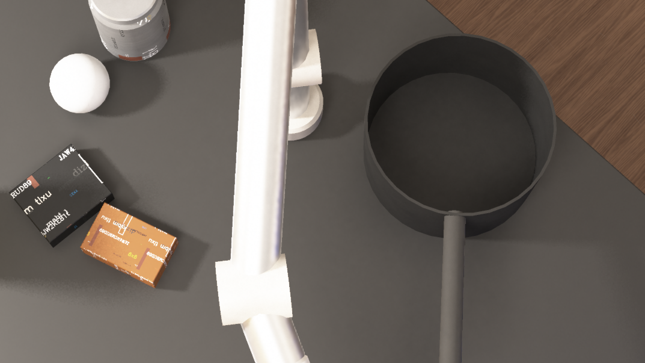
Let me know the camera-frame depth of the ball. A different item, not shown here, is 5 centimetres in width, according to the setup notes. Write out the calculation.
Real size ≈ 6.5 cm
Edge pixels: (50, 83), (109, 83)
Size in the image = 109 - 50 = 59 px
Focal length ≈ 1550 px
Distance from the camera = focal length * real size / size in the image = 1550 * 6.5 / 59 = 170.8 cm
